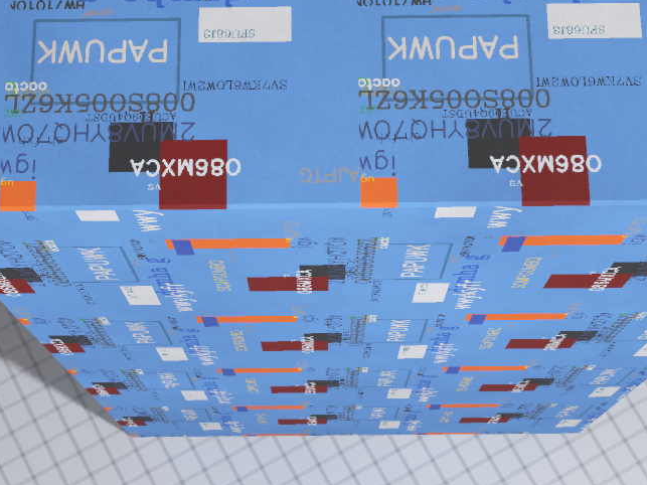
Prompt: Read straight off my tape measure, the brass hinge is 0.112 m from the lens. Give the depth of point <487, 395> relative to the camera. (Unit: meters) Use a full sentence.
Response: Relative to the camera, point <487, 395> sits at a depth of 0.467 m.

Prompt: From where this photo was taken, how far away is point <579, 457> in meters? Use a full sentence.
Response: Point <579, 457> sits 0.553 m from the camera.

